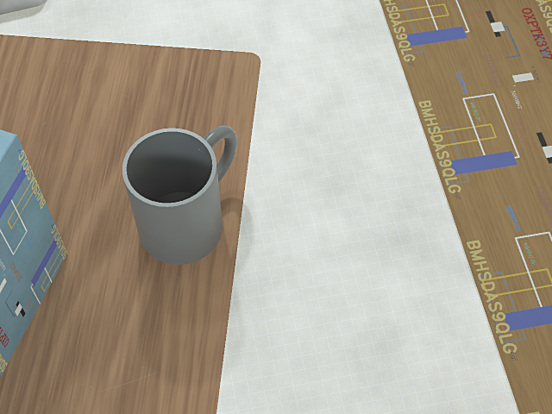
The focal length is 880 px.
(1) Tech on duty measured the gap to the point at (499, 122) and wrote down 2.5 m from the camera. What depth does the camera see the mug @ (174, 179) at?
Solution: about 0.947 m
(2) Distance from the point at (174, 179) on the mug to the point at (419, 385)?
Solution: about 0.333 m
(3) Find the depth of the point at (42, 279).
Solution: about 0.893 m
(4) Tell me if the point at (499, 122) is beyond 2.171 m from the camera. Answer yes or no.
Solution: yes
